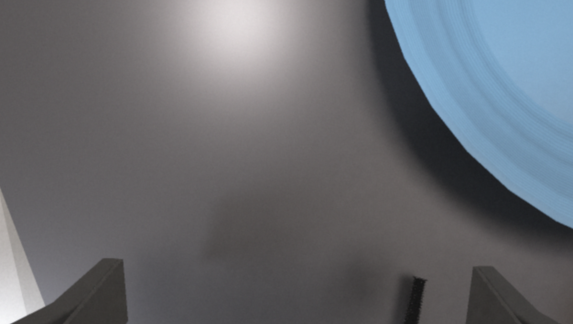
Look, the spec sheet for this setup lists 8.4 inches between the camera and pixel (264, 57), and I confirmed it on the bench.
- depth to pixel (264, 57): 8.4 inches.
